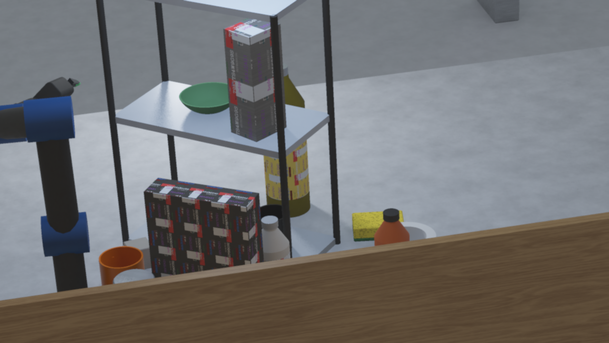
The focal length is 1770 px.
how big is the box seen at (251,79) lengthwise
0.22 m
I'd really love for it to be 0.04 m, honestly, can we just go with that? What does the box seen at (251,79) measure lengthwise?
0.22 m
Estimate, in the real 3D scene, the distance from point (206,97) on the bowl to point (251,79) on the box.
0.24 m
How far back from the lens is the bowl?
3.38 m
